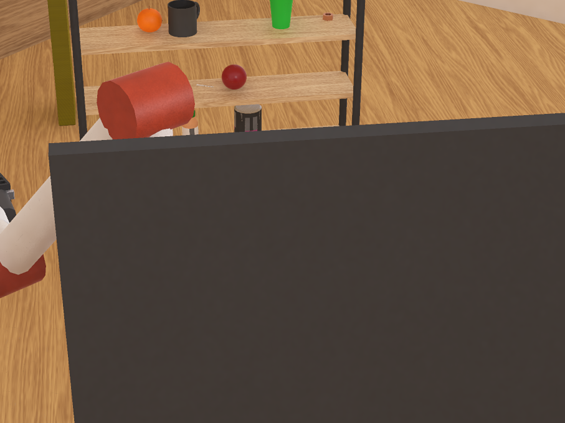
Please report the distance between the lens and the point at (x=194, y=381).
The range from the camera to the point at (x=194, y=381) is 38 in.
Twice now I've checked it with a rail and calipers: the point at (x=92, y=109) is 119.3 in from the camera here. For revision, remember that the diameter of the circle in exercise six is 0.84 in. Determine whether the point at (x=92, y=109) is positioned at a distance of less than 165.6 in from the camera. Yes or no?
yes
